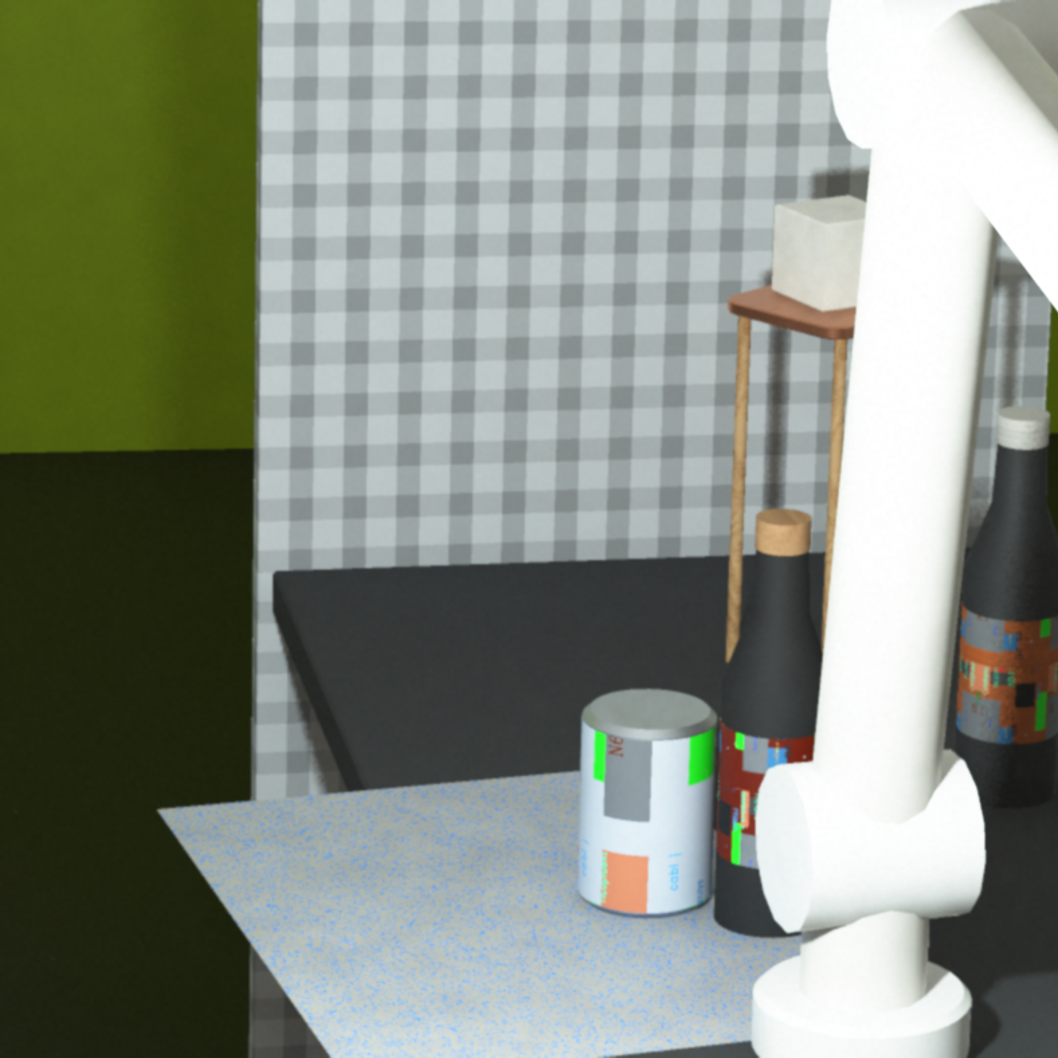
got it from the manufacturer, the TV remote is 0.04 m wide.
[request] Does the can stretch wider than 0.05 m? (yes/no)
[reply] yes
